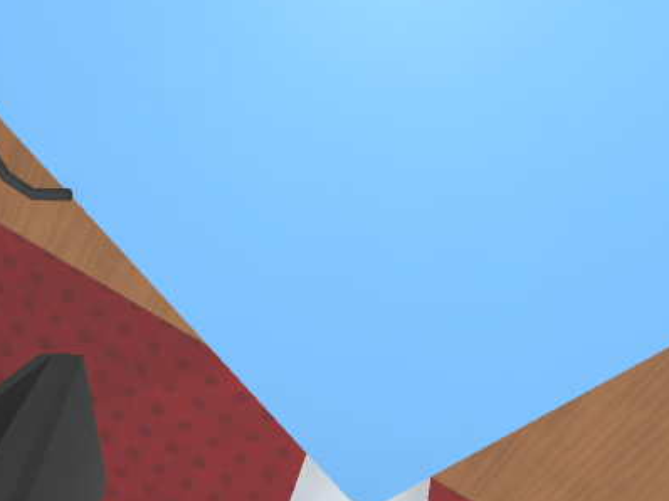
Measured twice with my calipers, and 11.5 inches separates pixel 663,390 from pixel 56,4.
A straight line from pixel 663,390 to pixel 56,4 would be 11.5 inches long.
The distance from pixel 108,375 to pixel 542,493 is 40.1 inches.
